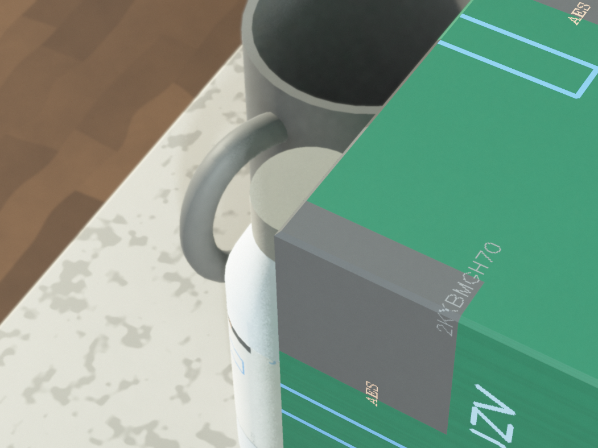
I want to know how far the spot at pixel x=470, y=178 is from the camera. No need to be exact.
roughly 24 cm
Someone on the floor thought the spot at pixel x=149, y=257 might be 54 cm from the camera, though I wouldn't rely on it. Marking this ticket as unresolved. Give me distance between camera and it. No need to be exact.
roughly 51 cm
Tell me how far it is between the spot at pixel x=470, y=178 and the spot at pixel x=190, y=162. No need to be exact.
roughly 30 cm
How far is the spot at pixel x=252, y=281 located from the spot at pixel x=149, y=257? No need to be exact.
roughly 12 cm
